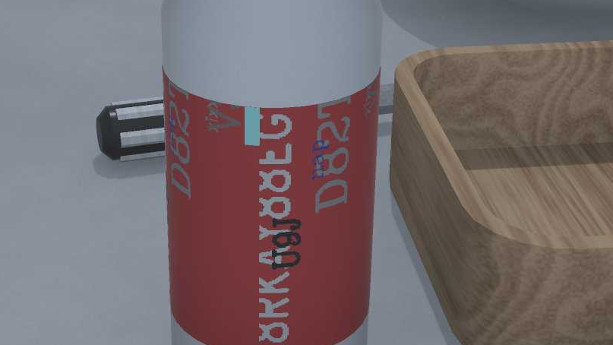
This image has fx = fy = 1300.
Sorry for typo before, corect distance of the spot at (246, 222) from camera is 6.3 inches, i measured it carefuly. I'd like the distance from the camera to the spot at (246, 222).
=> 6.3 inches.
